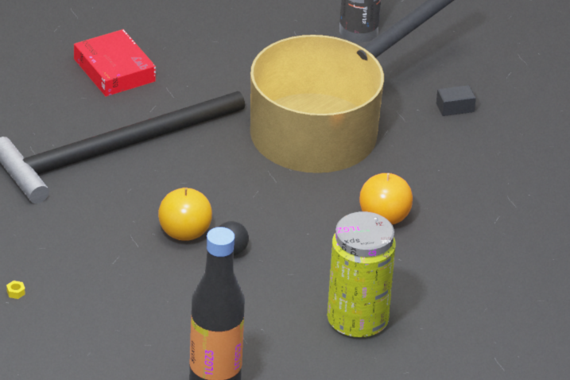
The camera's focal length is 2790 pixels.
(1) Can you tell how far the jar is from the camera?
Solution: 10.7 ft
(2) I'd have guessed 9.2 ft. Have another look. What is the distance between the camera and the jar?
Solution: 10.7 ft
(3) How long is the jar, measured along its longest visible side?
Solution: 0.5 ft
